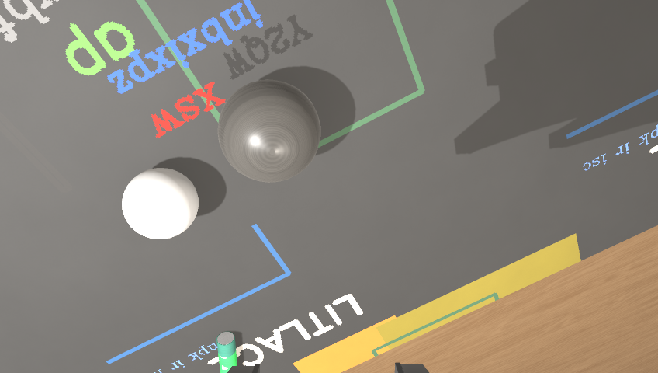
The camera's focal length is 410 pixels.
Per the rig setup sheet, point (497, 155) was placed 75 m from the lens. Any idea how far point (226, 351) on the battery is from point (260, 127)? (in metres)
Around 0.207 m
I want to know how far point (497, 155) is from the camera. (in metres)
About 0.298 m, going by the photo. Is 75 m a typo?
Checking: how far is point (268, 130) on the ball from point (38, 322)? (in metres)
Around 0.243 m
